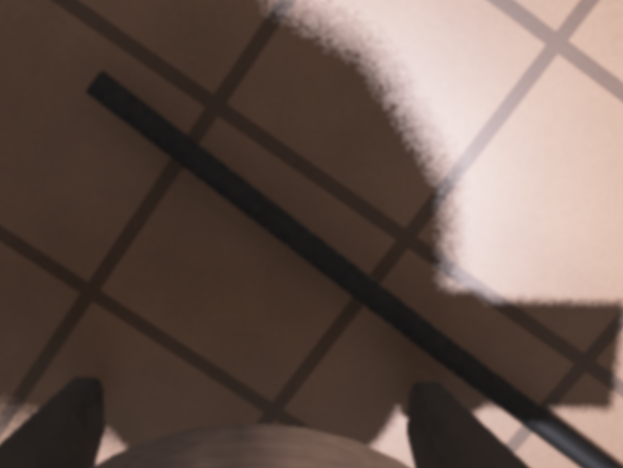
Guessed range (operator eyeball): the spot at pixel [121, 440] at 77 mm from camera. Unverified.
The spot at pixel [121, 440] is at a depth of 162 mm.
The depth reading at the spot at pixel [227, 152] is 150 mm.
